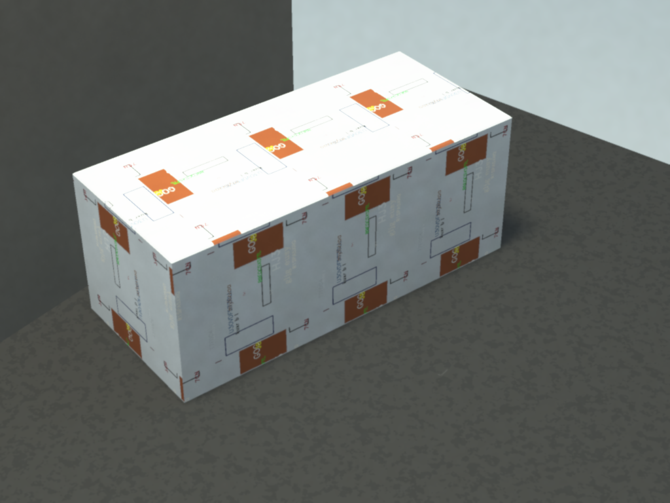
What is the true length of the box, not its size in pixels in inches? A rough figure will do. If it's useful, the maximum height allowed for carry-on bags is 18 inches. 10
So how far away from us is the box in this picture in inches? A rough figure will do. 27
